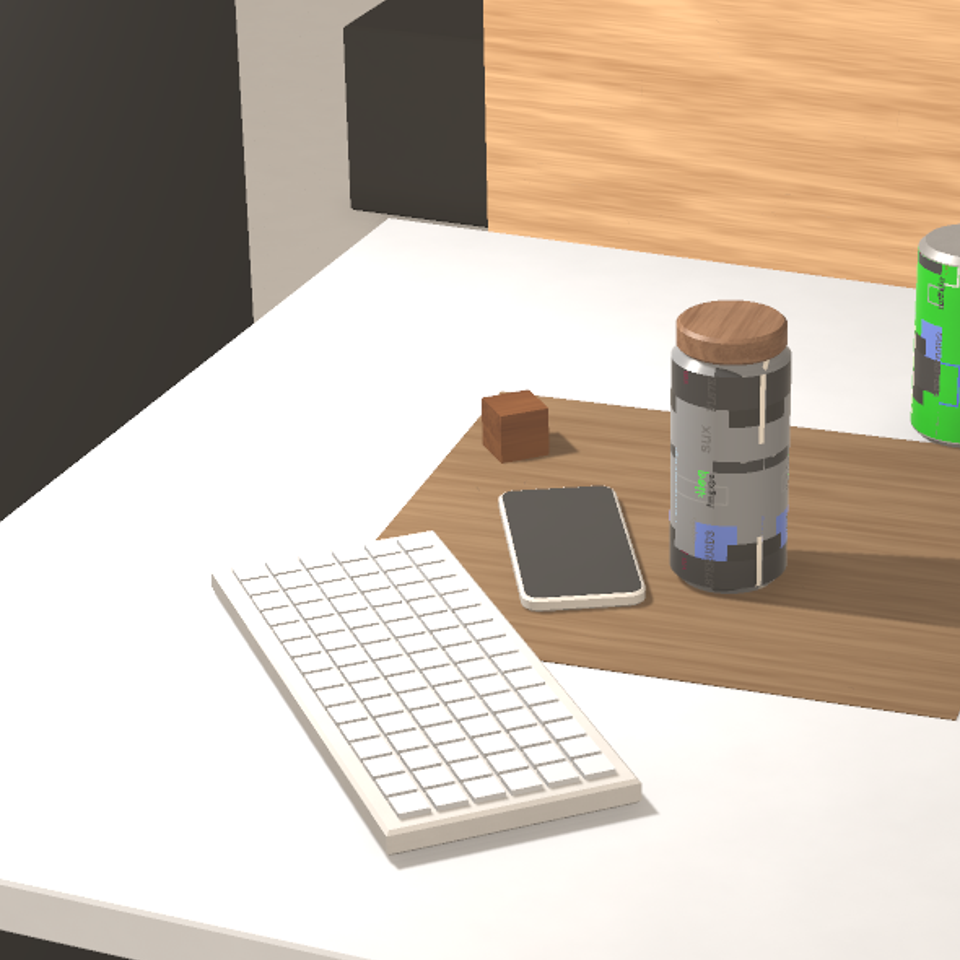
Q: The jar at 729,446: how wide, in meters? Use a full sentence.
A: The physical width of the jar at 729,446 comes out to 0.06 m.
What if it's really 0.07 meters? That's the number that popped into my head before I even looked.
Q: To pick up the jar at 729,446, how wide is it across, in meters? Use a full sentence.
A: The jar at 729,446 measures 0.06 m across.
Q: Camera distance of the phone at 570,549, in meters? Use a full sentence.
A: The distance between the lens and the phone at 570,549 is 1.76 m.
